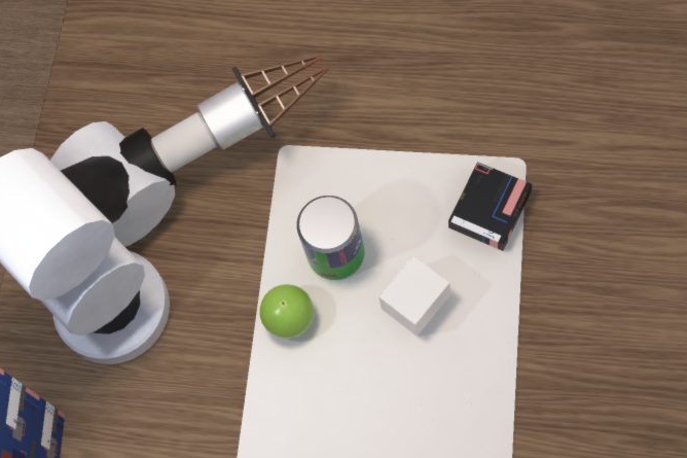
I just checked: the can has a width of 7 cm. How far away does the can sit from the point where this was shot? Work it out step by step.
True size = 7.0 cm (as stated)
Edge pixels: (303, 244), (359, 230)
Size in the image = √((359 - 303)² + (244 - 230)²) = 58 px
Focal length ≈ 1230 px
Distance = focal length · true size / size in the image = 1230 · 7.0 / 58 = 148.4 cm
